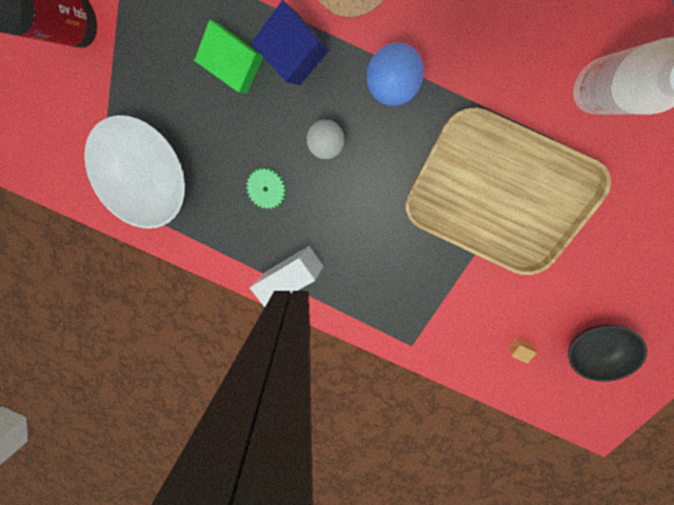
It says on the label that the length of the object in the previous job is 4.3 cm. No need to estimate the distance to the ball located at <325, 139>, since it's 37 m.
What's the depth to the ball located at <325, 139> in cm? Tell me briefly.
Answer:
I think there's been a mix-up: it looks like 36.6 cm, not 37 m.
